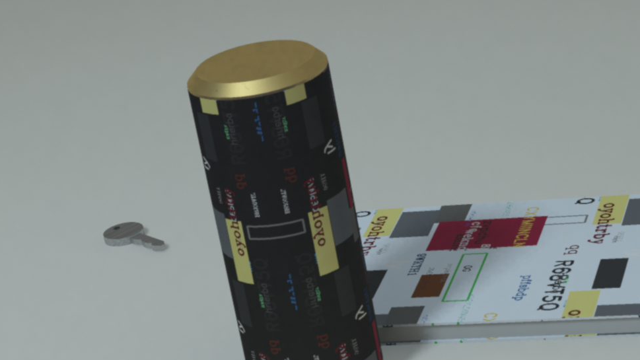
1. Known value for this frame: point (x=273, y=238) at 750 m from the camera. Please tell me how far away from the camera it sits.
Roughly 750 mm. The 750 m figure must have the wrong number or unit.
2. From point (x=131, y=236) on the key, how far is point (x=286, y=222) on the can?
231 mm
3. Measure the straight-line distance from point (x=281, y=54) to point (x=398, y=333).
133 mm
